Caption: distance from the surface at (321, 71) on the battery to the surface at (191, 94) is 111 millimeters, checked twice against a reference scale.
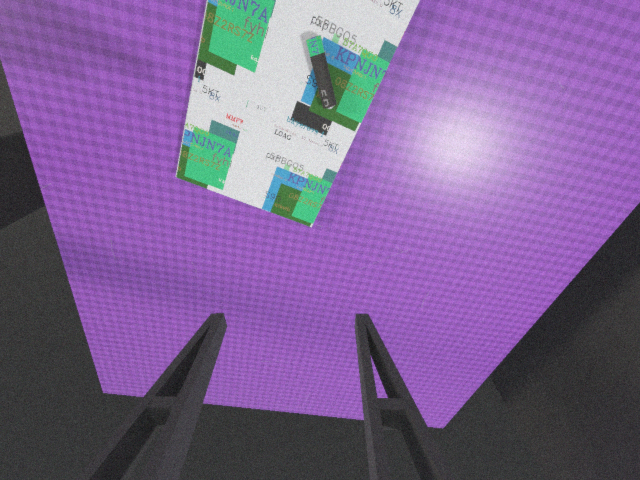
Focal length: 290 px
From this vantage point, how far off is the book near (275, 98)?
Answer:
That's 247 millimeters.
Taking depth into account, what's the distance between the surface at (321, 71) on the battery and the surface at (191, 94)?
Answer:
I get 111 millimeters.
